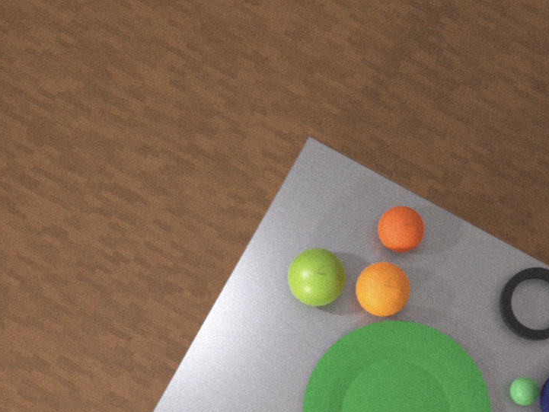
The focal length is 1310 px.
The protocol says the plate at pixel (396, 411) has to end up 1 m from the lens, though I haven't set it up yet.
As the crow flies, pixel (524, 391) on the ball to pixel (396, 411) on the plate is 0.18 m.
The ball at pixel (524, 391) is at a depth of 1.82 m.
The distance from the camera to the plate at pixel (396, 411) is 1.85 m.
